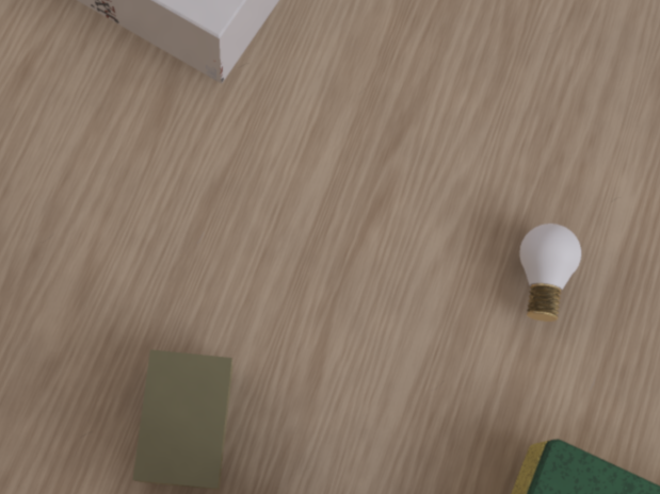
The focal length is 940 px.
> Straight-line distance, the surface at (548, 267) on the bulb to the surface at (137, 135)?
around 17.1 centimetres
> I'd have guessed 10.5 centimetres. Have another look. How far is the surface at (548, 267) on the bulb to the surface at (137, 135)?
around 17.1 centimetres
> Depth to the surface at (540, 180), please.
around 39.2 centimetres
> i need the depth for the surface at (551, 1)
around 41.5 centimetres
